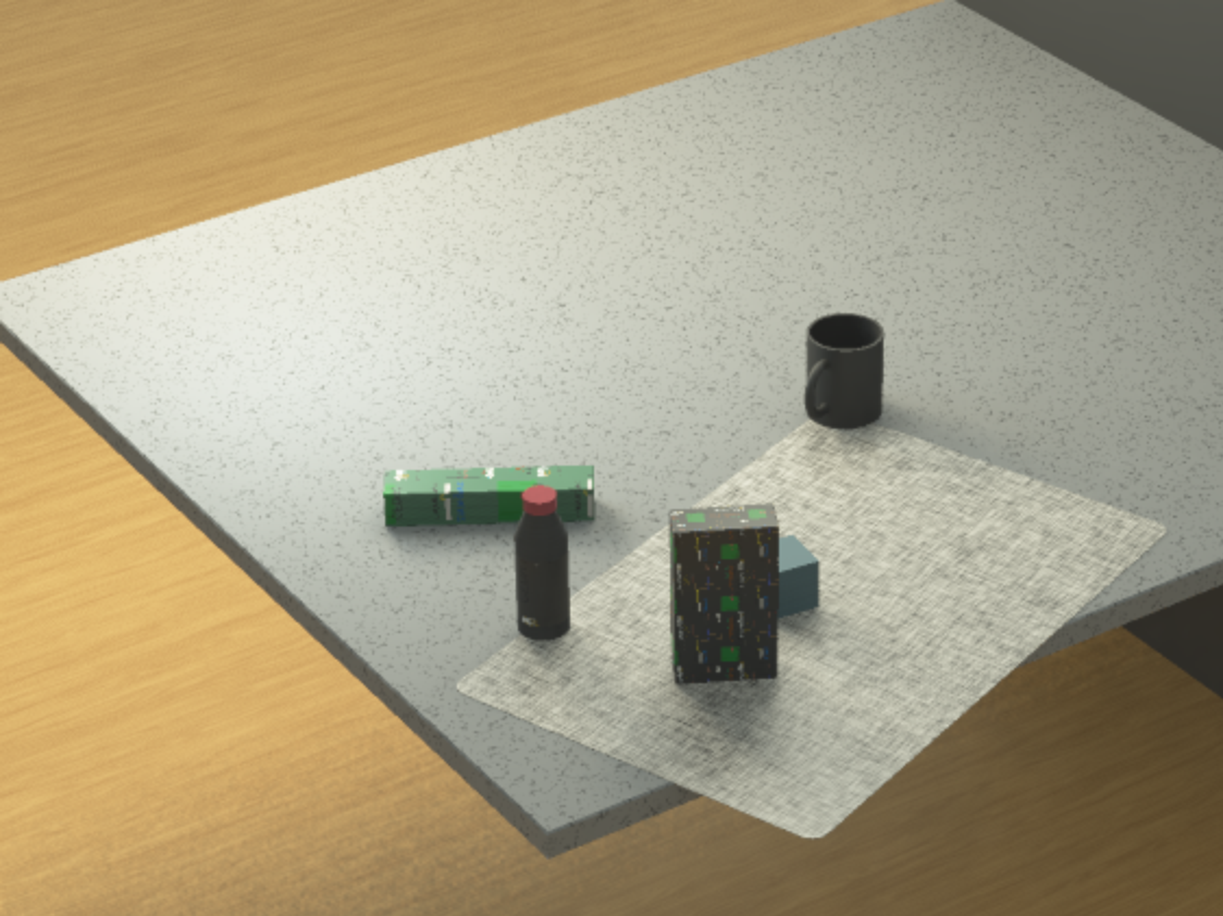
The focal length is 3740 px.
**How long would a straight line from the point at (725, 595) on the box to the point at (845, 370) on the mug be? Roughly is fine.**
~0.5 m

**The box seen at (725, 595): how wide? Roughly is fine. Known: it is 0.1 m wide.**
0.1 m

